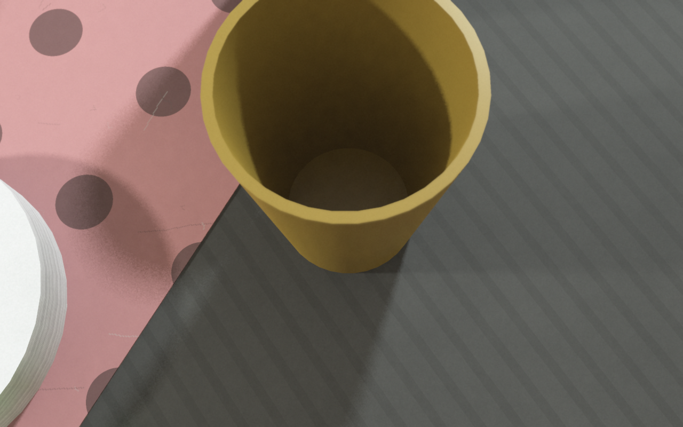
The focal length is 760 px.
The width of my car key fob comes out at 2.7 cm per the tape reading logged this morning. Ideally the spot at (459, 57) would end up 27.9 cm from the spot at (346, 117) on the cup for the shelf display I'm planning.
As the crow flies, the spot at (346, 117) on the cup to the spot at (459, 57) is 7.3 cm.
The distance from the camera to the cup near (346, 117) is 26.4 cm.
